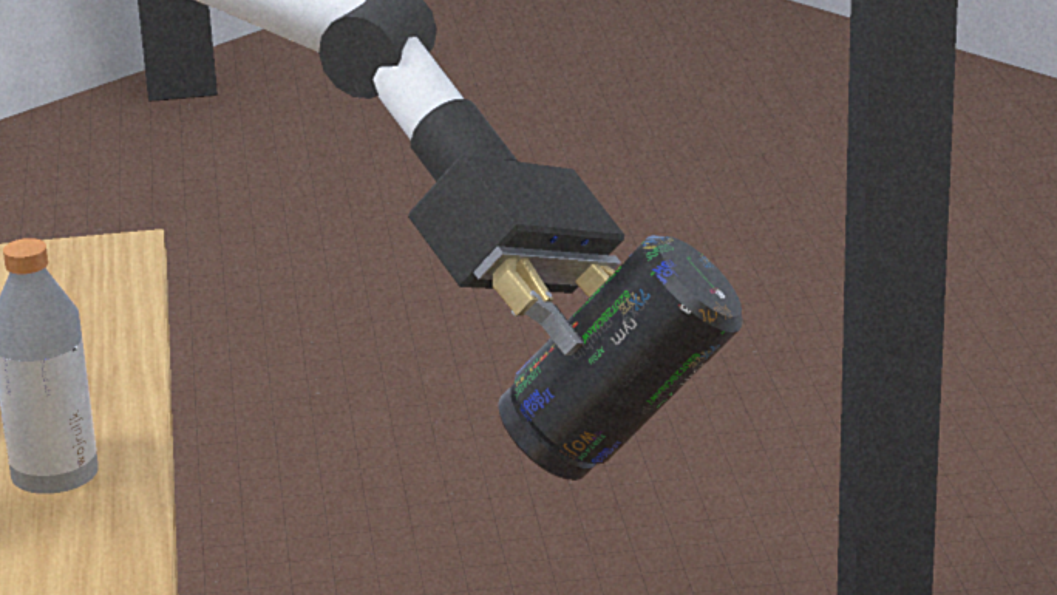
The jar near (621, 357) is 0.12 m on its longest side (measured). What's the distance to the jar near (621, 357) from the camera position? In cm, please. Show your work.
Real size = 12.0 cm, as given
Endpoints: (524, 453), (712, 265)
Apparent size = √((712 − 524)² + (453 − 265)²) = 266 px
Focal length ≈ 2570 px
Depth = focal length × real size / apparent size = 2570 × 12.0 / 266 = 115.9 cm
